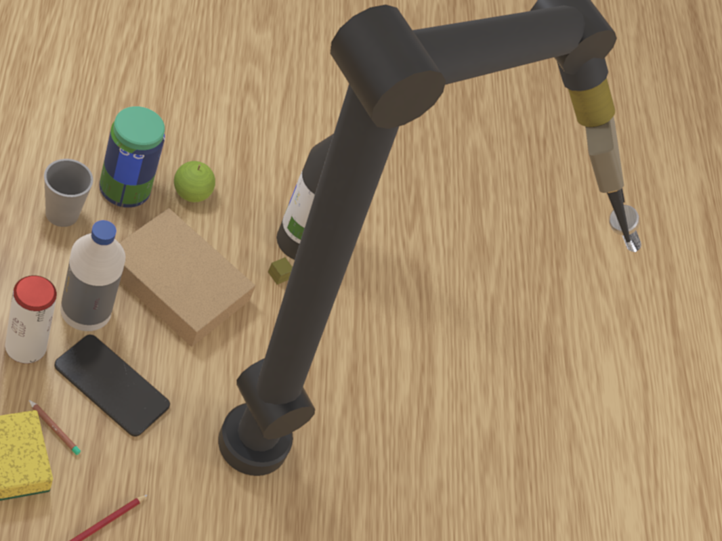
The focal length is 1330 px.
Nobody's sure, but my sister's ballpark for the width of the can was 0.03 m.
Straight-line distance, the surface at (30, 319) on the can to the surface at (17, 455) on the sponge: 0.17 m.
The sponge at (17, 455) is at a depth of 1.61 m.
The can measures 0.05 m across.
